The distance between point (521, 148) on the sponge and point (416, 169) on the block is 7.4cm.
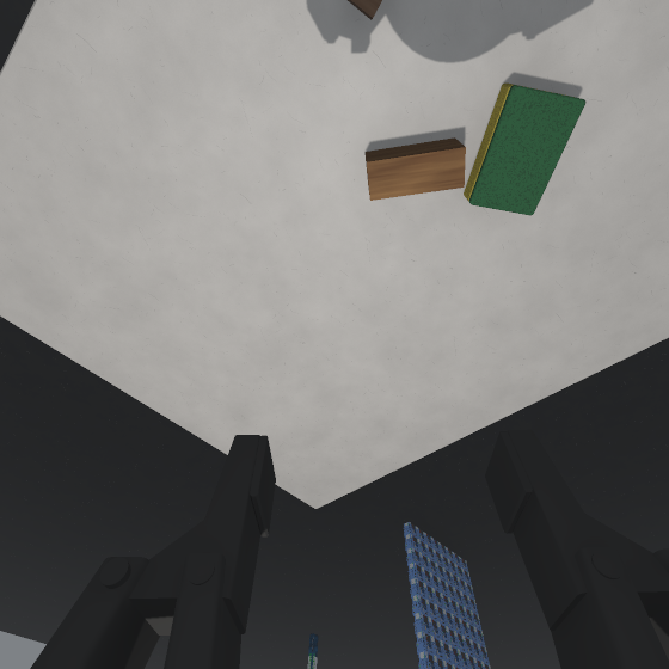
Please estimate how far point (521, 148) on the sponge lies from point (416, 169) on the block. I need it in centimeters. I get 7.4cm.
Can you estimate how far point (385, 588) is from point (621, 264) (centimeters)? Straight line: 216.9cm.
